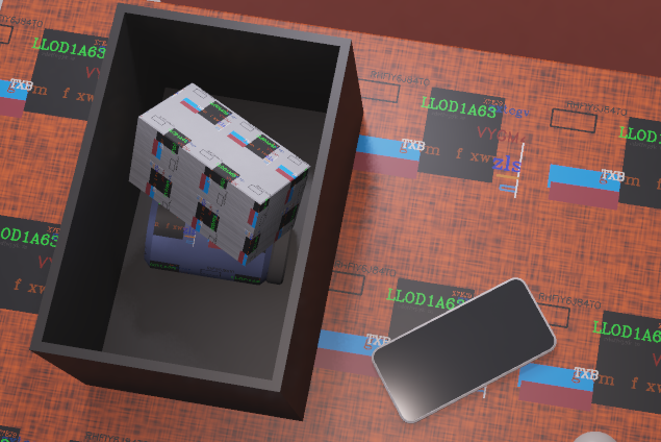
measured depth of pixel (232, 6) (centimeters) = 188.2
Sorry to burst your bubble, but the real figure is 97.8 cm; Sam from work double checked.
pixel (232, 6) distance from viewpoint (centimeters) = 97.8
